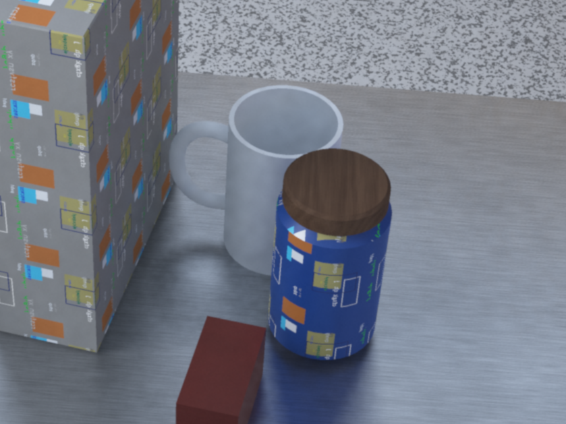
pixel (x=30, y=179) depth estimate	77cm.
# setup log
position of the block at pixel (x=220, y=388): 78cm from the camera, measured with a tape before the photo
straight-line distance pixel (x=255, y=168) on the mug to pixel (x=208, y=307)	9cm.
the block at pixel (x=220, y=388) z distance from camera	78cm.
